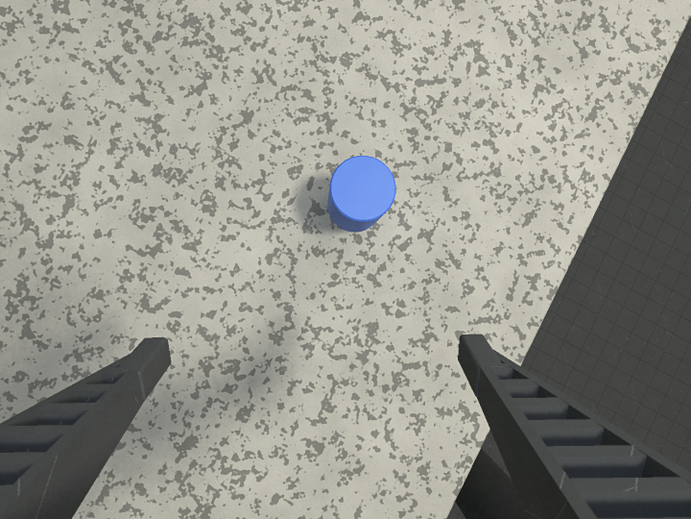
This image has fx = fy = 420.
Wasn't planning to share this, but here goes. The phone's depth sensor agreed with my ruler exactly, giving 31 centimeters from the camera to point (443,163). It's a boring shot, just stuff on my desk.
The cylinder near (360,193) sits 25 centimeters from the camera.
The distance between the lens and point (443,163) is 31 centimeters.
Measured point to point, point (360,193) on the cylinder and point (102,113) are 20 centimeters apart.
